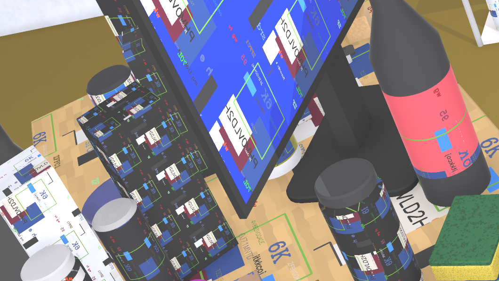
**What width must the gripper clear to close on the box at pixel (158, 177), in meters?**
0.08

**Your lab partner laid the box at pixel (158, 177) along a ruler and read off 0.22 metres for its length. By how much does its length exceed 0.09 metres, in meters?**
0.13

